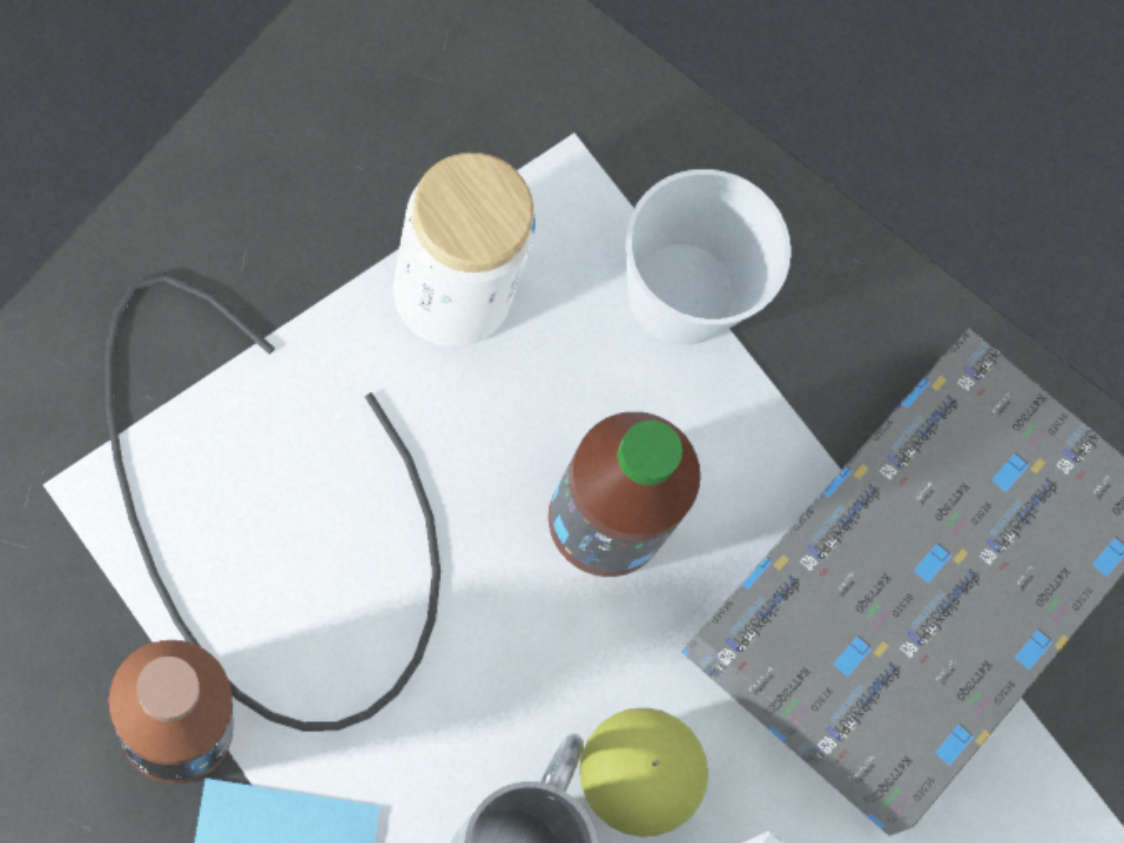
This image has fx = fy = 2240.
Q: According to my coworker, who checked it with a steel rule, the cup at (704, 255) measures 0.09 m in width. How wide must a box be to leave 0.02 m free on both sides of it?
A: 0.13 m.
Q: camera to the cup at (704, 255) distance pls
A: 1.24 m.
